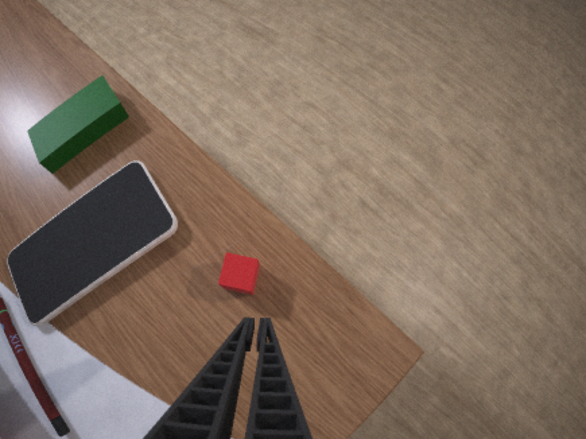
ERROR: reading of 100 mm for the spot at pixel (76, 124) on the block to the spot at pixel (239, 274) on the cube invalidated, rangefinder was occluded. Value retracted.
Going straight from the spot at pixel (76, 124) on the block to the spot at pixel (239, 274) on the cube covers 189 mm.
